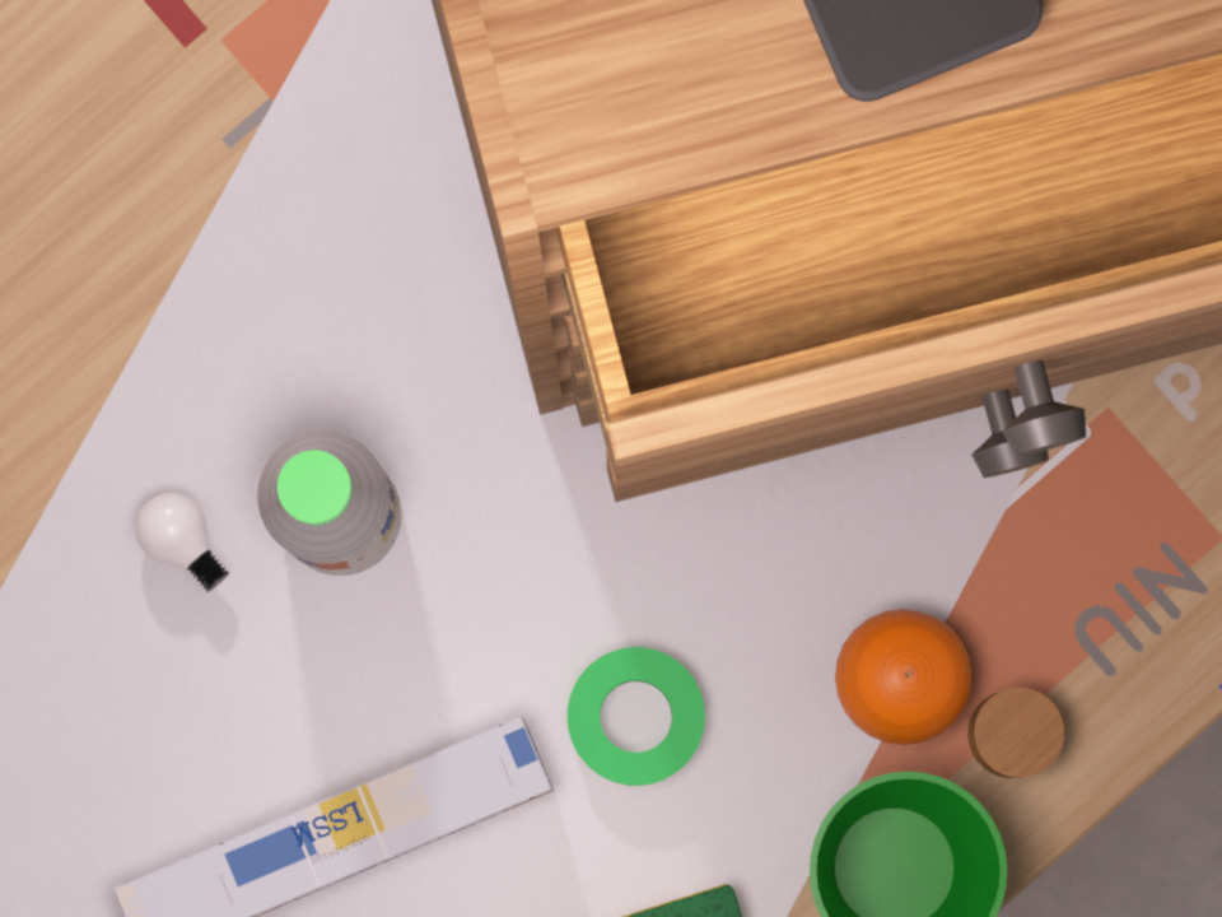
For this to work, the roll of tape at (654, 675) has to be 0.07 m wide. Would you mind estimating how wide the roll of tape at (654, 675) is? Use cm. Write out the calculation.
Distance from the camera ~ 170.9 cm
Opposite edges: (567, 716), (704, 716)
Apparent size = 704 - 567 = 137 px
Focal length ~ 3850 px
Physical size = distance from the camera * apparent size / focal length = 170.9 * 137 / 3850 = 6.1 cm
